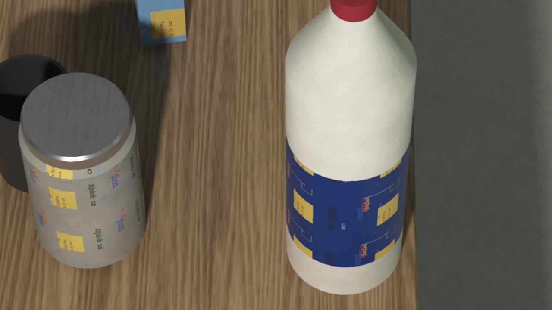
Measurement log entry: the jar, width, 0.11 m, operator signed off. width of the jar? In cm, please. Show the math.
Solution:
True size = 11.0 cm (given)
No estimate is needed, so the answer is 11.0 cm.
